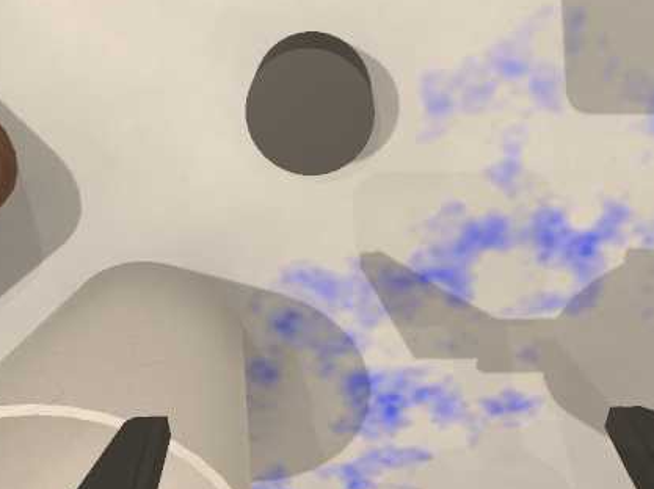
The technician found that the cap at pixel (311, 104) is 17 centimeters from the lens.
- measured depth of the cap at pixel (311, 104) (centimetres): 17
